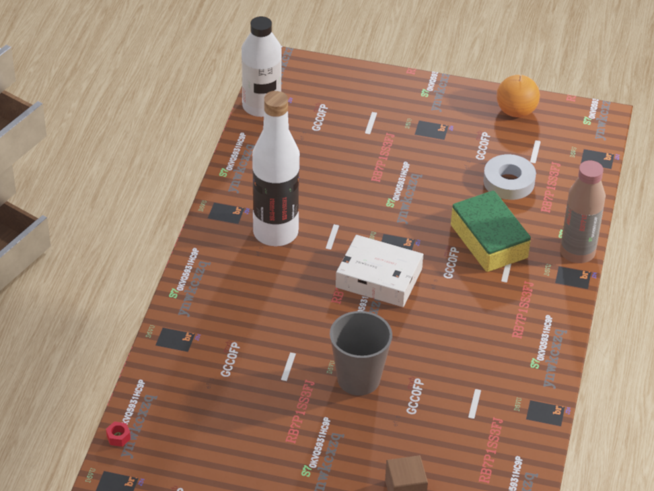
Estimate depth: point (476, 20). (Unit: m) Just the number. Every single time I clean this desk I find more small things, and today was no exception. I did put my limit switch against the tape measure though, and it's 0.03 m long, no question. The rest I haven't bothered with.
4.11

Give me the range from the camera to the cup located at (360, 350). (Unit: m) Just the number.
2.29

